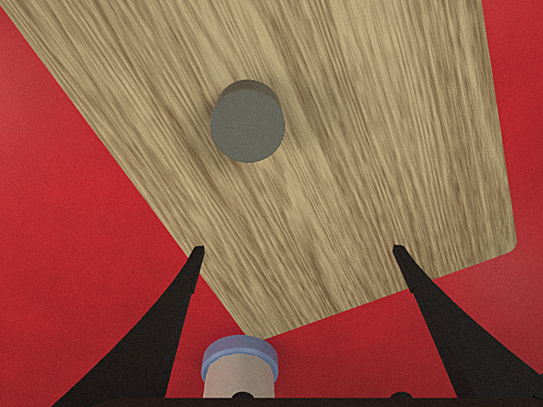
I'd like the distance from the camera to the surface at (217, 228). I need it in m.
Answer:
0.336 meters
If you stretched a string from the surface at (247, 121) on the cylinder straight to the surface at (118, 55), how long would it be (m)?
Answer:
0.109 meters
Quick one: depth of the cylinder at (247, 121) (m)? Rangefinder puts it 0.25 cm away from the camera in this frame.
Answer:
That 0.25 cm doesn't fit this picture. I'd estimate 0.249 meters.
